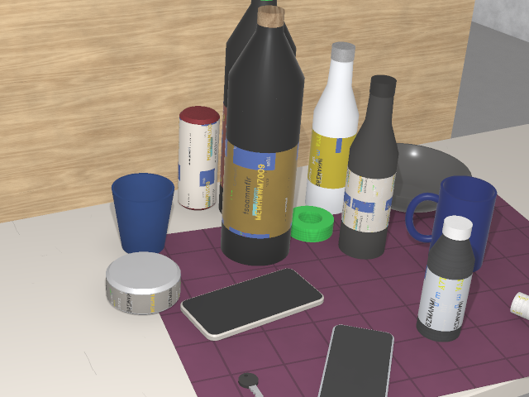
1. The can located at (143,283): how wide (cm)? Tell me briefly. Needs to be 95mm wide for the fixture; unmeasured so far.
8.3 cm, roughly.
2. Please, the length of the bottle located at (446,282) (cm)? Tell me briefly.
My estimate is 14.6 cm.
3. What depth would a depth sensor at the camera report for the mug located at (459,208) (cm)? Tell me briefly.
Maybe 110.7 cm.
